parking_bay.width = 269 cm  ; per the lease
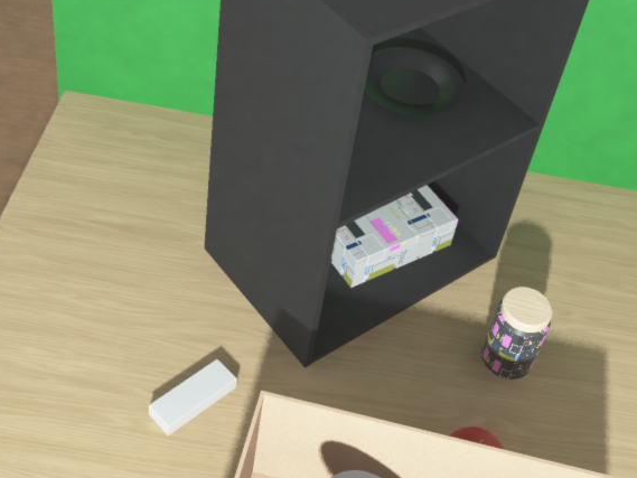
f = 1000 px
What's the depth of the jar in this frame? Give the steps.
Actual span ≈ 13.2 cm
Opposite edges: (499, 376), (534, 290)
Span in pixels = √((534 - 499)² + (376 - 290)²) = 93 px
Depth = focal length · actual span / span in pixels = 1000 · 13.2 / 93 = 141.9 cm
